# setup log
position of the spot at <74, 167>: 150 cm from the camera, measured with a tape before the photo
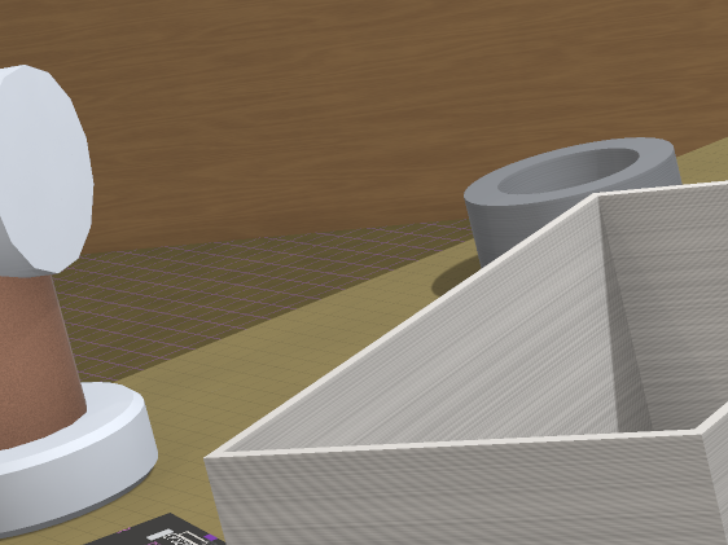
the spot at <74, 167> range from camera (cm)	150
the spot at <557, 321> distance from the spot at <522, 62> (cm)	331
